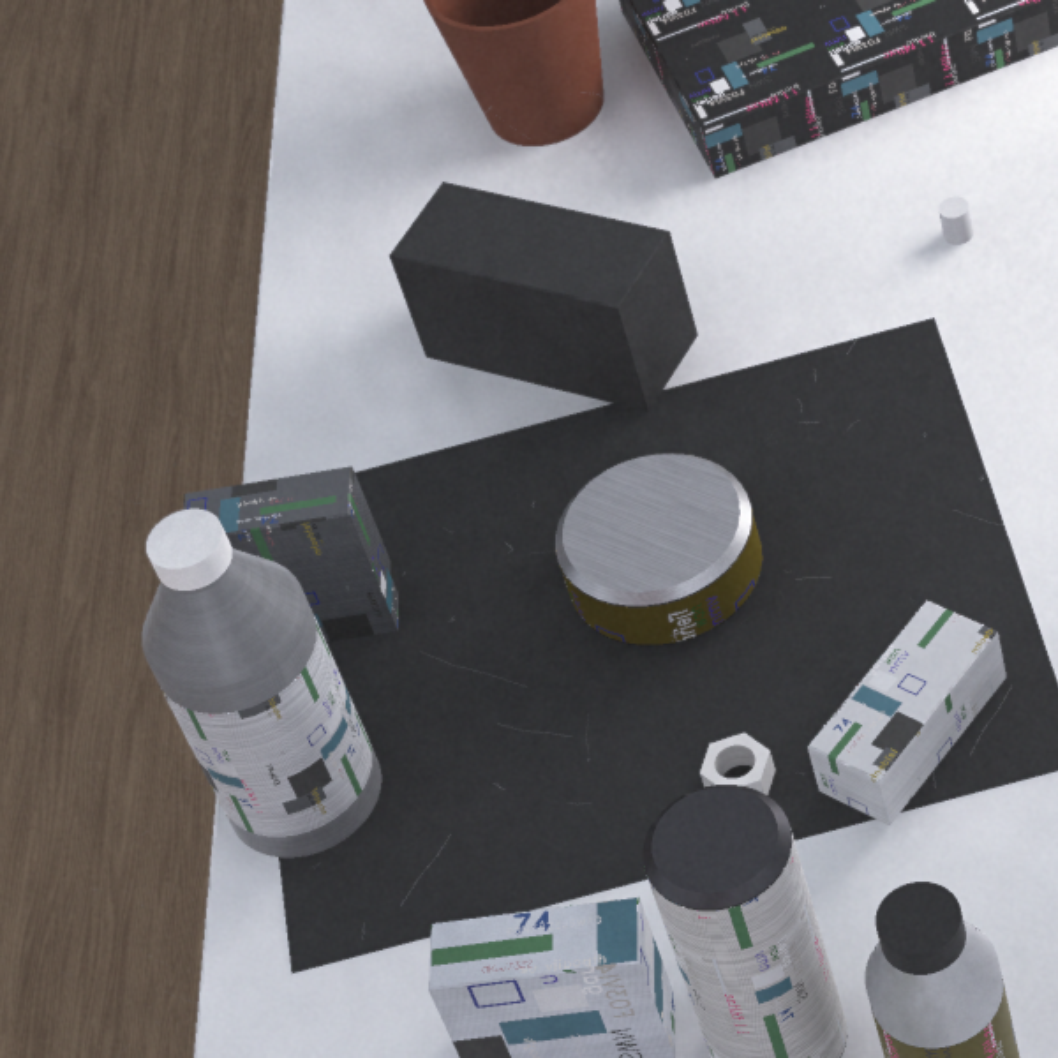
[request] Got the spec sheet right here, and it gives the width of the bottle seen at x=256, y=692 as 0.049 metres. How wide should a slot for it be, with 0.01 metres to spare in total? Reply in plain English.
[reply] That would be 0.059 metres.
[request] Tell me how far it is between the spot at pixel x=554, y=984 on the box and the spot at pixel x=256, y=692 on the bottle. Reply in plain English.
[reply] 0.127 metres
